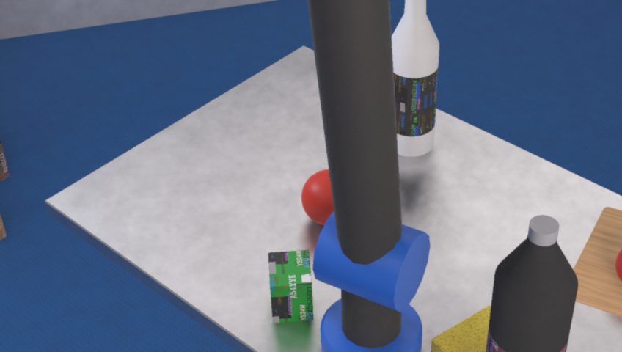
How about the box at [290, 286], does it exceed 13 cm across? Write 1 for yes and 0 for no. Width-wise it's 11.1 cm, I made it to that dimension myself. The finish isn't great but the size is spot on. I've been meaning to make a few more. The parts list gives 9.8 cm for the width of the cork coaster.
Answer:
0.
